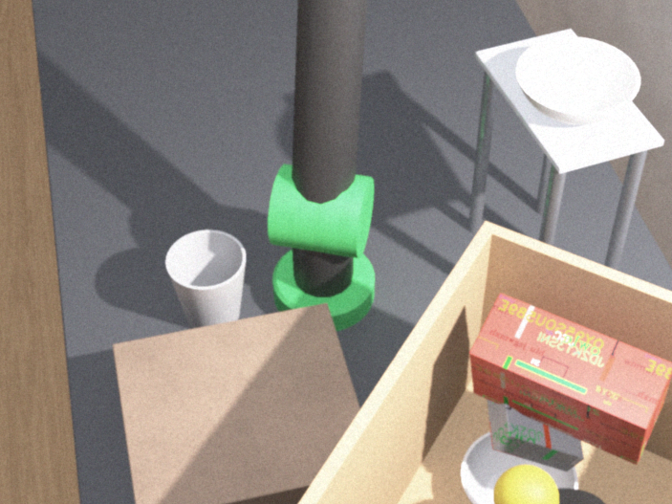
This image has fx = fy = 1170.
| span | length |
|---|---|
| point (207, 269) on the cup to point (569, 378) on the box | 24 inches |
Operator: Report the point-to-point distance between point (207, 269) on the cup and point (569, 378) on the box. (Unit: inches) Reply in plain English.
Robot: Going straight from point (207, 269) on the cup to point (569, 378) on the box covers 24 inches.
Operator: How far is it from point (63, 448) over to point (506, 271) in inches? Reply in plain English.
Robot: A straight line from point (63, 448) to point (506, 271) would be 64.1 inches long.
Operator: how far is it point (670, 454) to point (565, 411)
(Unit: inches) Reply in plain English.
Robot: The distance from point (670, 454) to point (565, 411) is 10.1 inches.
